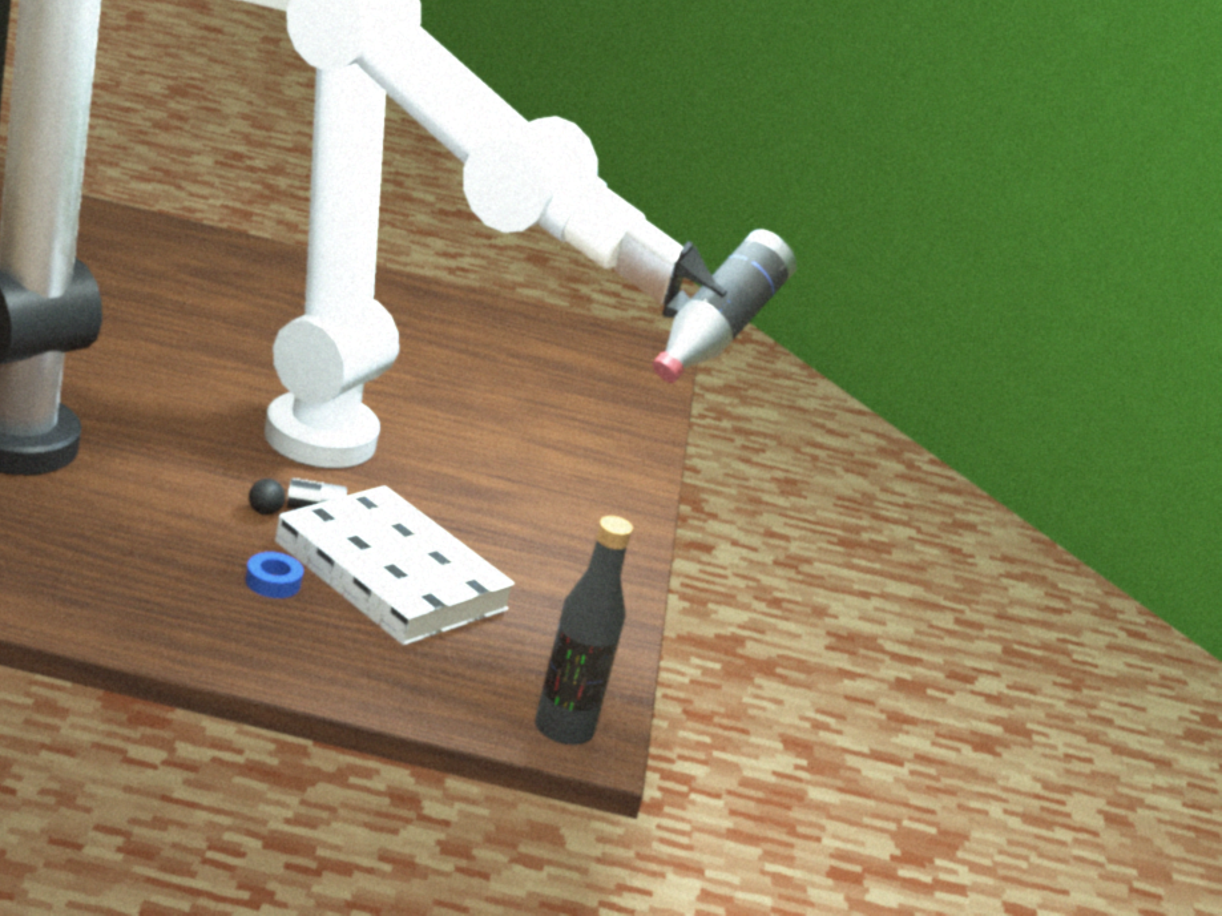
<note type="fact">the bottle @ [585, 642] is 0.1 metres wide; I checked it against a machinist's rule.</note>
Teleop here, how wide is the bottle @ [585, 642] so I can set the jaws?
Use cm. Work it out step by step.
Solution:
True span ~ 10.0 cm (from the question)
Answer: 10.0 cm
